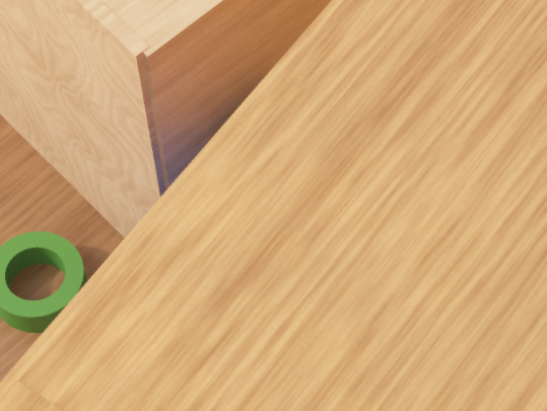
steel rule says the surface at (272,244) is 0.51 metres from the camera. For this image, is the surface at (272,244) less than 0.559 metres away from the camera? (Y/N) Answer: Y
